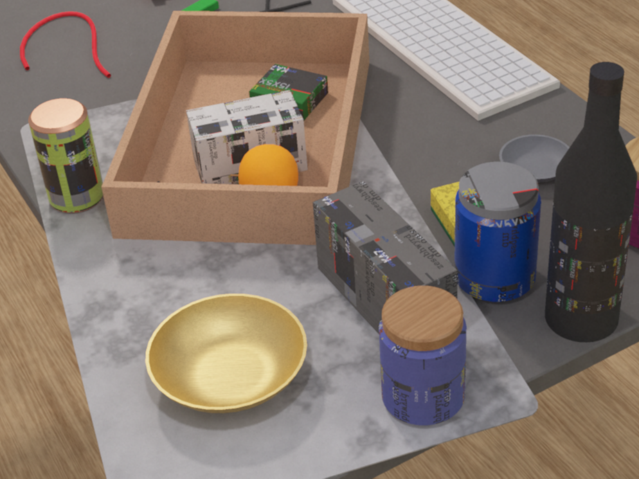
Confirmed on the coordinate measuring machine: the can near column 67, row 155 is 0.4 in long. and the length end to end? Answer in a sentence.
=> Roughly 0.4 ft. The 0.4 in figure must have the wrong number or unit.
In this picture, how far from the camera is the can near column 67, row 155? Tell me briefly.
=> Looks like 4.6 ft.
